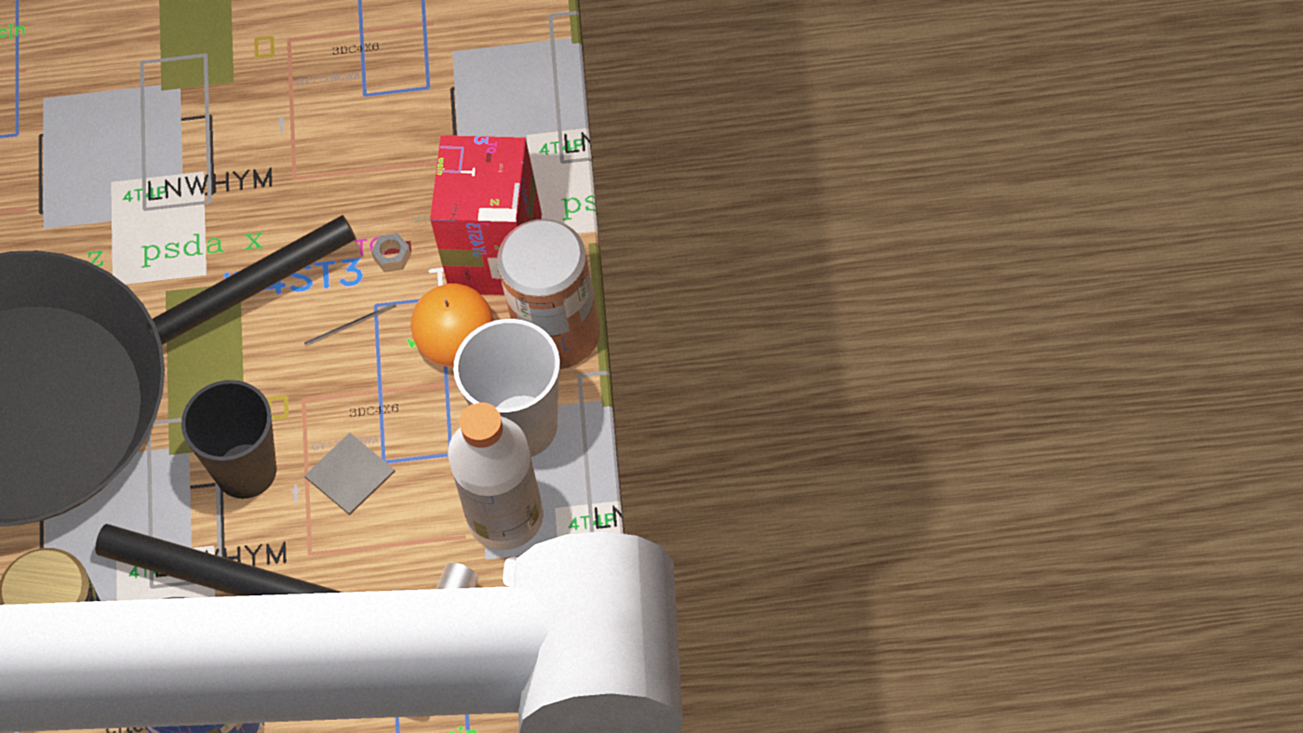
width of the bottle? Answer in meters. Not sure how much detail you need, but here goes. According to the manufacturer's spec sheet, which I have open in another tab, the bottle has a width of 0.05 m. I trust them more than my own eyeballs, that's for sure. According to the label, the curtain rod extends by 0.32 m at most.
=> 0.05 m
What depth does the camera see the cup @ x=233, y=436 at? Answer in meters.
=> about 2.57 m
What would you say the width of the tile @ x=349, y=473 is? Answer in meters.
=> about 0.04 m
